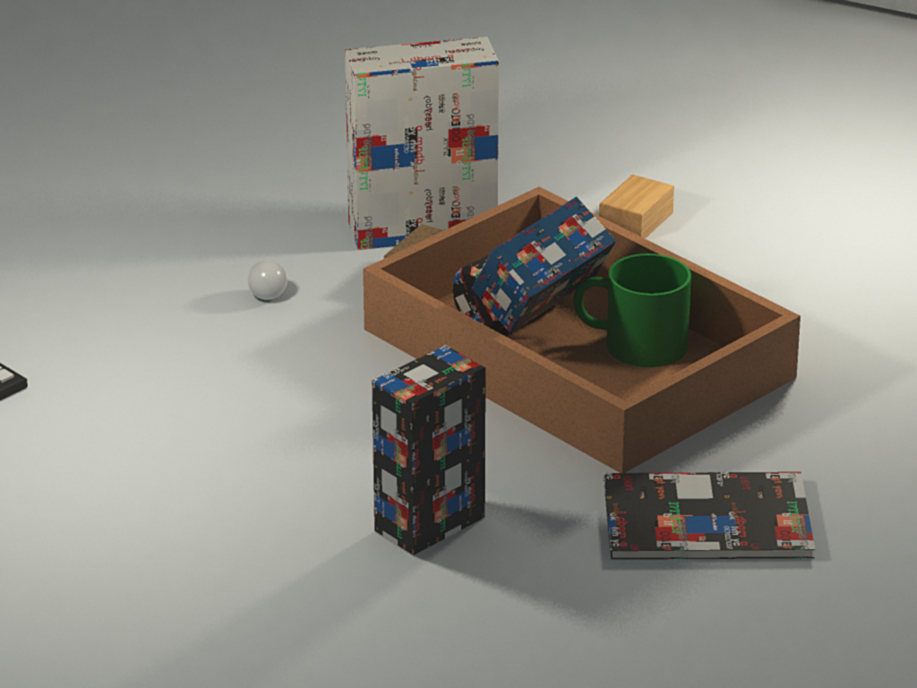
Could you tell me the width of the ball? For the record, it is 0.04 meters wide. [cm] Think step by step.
Real span = 4.0 cm (your figure)
So the width is 4.0 cm.
